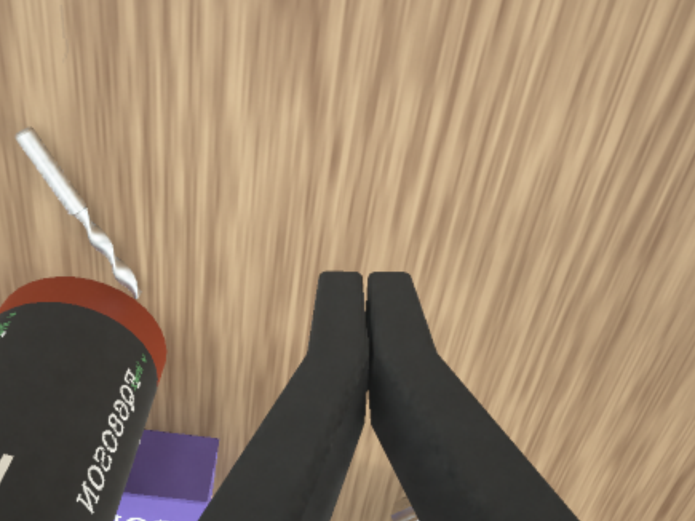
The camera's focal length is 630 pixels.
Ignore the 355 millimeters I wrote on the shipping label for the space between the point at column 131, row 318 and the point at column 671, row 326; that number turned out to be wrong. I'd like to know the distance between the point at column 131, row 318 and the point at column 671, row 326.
The 3D distance between the point at column 131, row 318 and the point at column 671, row 326 comes to 206 millimeters.
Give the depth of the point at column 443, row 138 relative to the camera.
The camera is separated from the point at column 443, row 138 by 203 millimeters.
